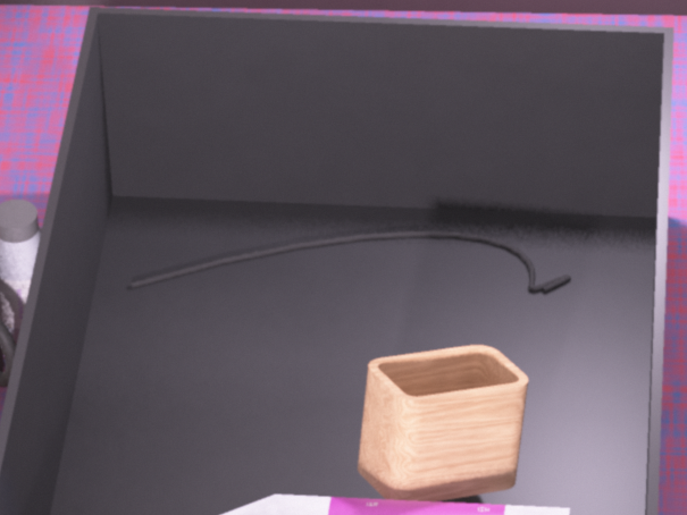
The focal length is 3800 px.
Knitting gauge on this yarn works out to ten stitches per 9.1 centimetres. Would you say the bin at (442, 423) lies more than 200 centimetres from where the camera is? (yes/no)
Yes.

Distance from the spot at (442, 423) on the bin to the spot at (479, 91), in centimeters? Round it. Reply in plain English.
It comes to 32 centimetres.

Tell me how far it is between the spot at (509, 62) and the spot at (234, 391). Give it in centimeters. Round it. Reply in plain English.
They're about 29 centimetres apart.

